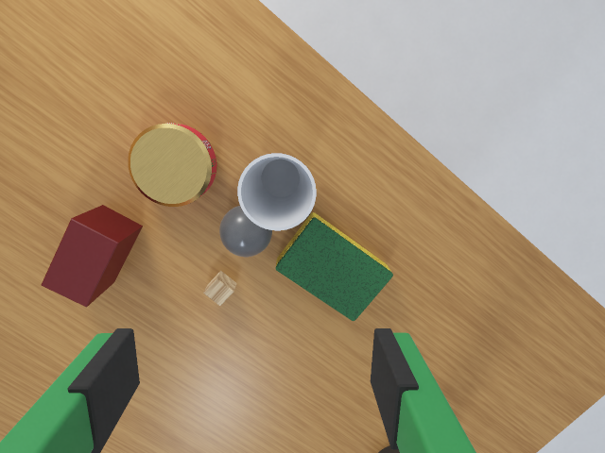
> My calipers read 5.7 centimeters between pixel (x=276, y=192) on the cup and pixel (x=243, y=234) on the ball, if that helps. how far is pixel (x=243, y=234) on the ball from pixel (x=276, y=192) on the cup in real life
5.7 centimeters.
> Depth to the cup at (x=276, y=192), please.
Approximately 34.3 centimeters.
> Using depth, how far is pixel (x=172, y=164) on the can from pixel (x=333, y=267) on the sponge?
Approximately 16.4 centimeters.
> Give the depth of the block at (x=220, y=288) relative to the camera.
Approximately 34.9 centimeters.
